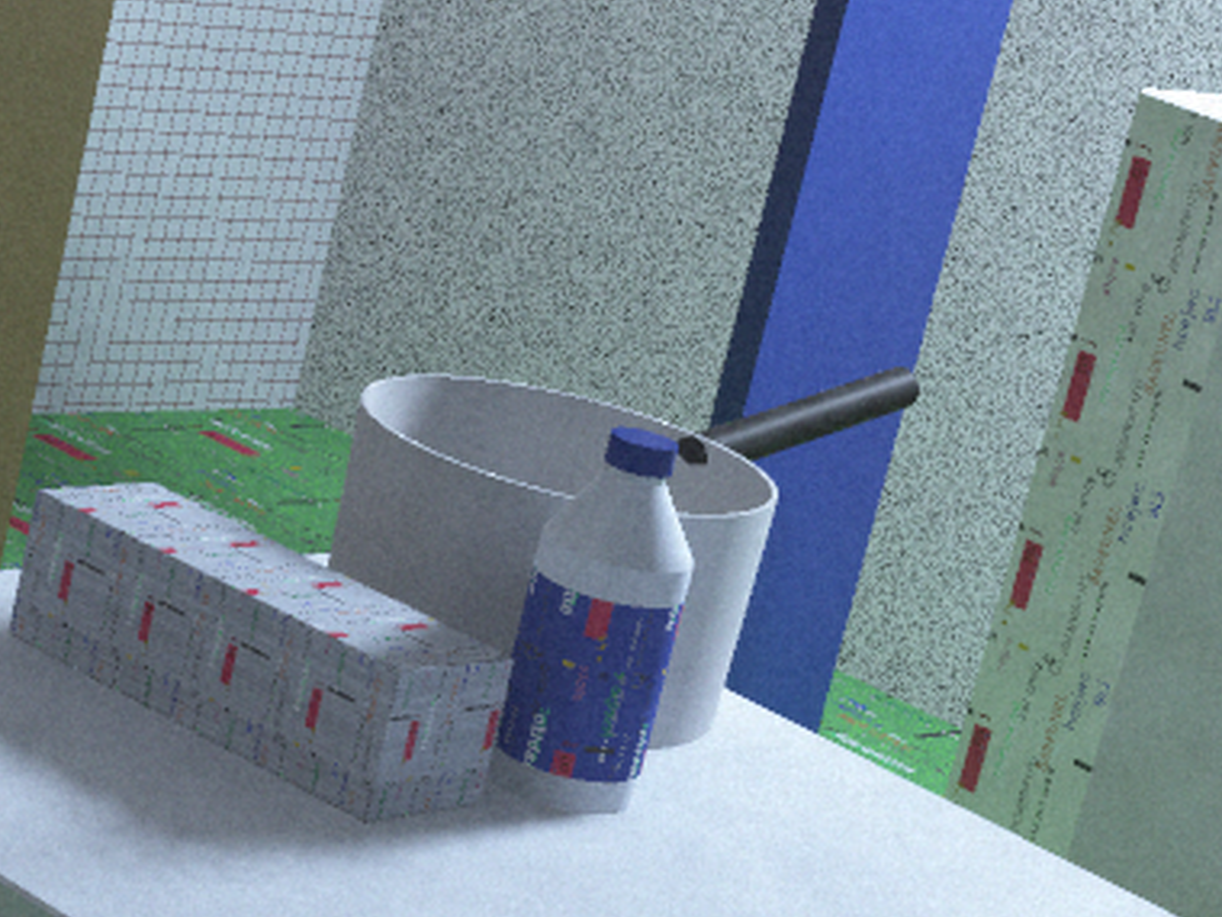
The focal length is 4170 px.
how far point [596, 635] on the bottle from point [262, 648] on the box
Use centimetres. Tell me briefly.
Just about 14 centimeters.

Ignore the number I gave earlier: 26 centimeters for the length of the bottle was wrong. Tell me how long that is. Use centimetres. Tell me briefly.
around 17 centimeters

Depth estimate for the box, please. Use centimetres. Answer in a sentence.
I'd estimate 176 centimeters.

